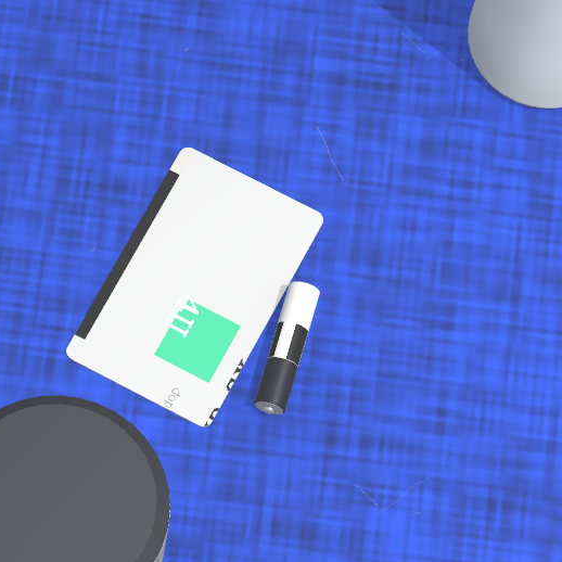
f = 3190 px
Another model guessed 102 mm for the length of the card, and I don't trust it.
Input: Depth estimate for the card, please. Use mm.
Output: 1063 mm
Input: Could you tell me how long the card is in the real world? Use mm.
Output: 85 mm
